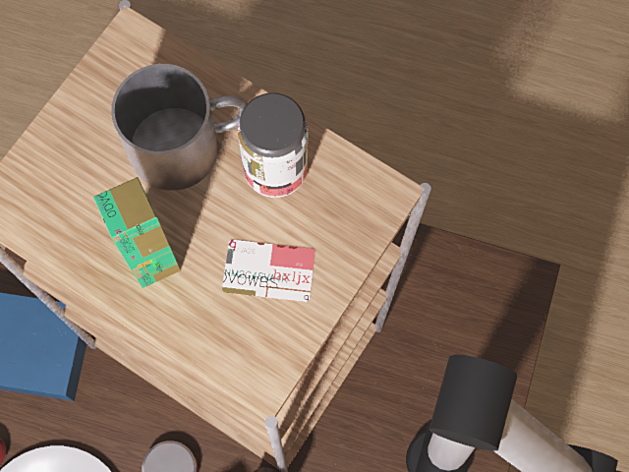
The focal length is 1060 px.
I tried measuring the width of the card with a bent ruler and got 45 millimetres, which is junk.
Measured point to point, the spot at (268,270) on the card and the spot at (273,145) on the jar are 148 millimetres apart.
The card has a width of 52 millimetres.
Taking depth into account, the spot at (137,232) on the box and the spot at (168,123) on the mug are 227 millimetres apart.
